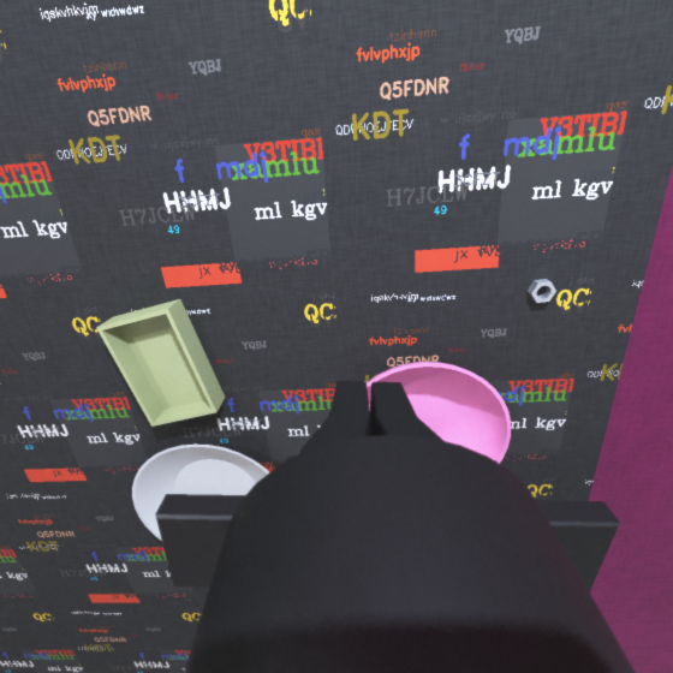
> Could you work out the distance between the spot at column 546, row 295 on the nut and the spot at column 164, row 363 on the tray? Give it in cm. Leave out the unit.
32.6
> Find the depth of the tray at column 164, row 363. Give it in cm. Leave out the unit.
34.7
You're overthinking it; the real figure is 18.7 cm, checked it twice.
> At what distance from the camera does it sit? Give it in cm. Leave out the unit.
18.7
